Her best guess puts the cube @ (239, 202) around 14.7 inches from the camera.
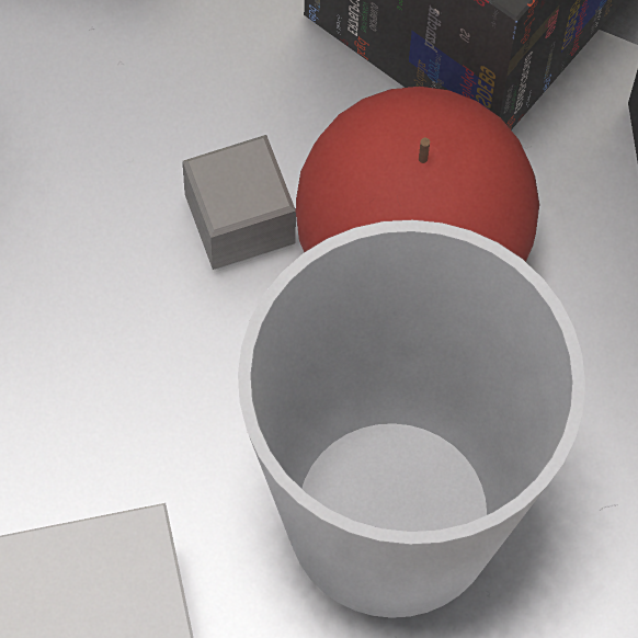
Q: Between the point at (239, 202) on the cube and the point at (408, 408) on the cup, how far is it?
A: 2.9 inches.
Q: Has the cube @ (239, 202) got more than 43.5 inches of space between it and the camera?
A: Nope.
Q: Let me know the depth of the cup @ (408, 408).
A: 28 inches.
